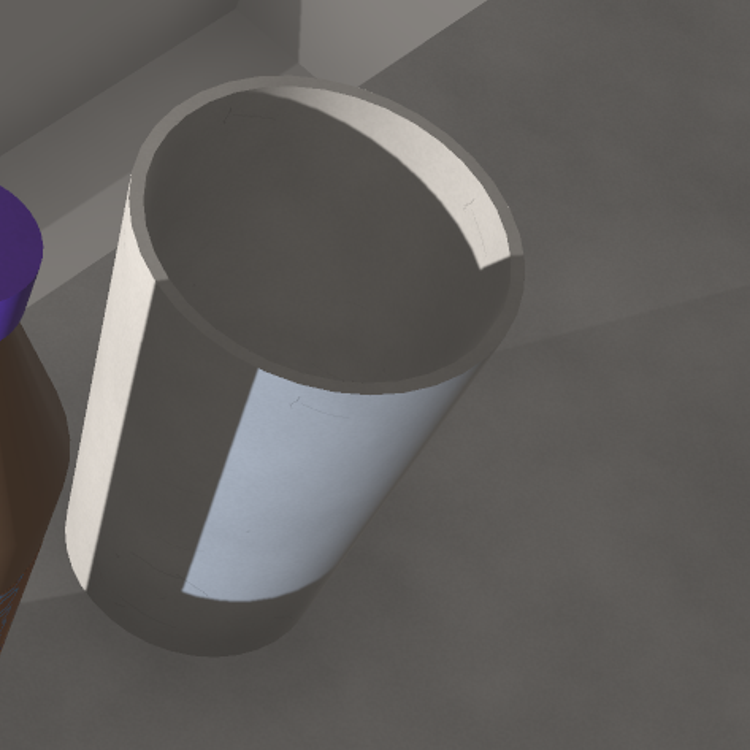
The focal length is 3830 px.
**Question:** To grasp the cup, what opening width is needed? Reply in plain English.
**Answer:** The cup: about 7.6 cm.

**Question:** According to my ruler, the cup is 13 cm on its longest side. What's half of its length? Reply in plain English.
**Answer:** It works out to 6.5 cm.

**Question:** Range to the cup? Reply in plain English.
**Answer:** 84 cm.

